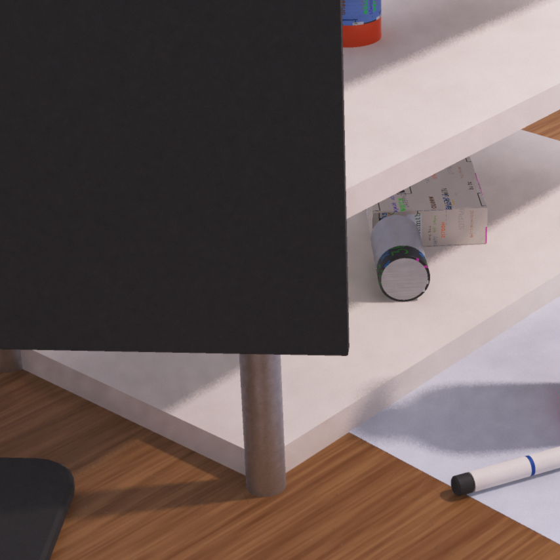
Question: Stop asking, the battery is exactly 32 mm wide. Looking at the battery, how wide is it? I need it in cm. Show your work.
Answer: True size = 3.2 cm (from the question)
So the width is 3.2 cm.
